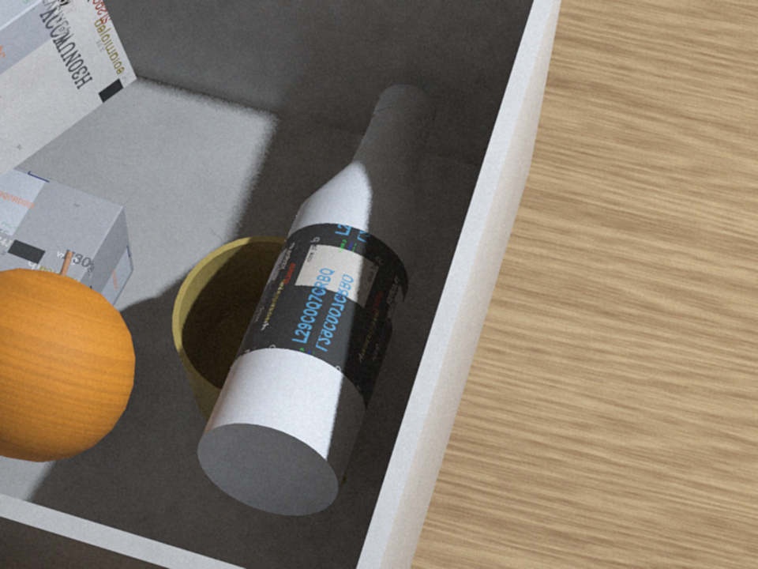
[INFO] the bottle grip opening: 2 inches.
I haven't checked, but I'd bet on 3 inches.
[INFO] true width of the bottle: 2 inches.
